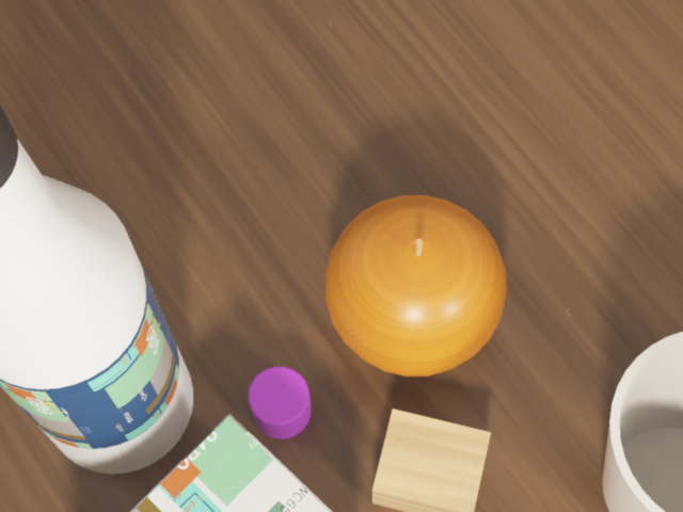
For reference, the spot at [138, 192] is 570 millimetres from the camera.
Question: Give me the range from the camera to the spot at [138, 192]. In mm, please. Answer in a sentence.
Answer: That's 570 millimetres.

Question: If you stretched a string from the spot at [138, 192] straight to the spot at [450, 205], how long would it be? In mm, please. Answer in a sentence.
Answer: It comes to 153 millimetres.

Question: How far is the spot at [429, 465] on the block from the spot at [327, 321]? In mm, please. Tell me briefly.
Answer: 85 millimetres

